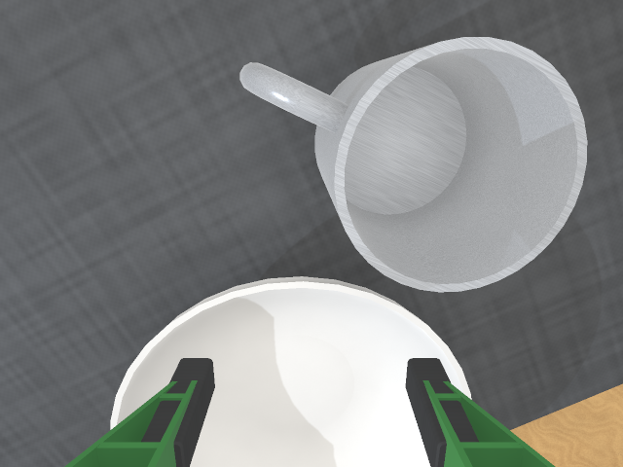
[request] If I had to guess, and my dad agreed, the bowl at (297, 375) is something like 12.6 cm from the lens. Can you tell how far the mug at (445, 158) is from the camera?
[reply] 21.4 cm
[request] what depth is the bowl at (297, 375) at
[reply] 24.9 cm
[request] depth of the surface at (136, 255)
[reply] 22.4 cm
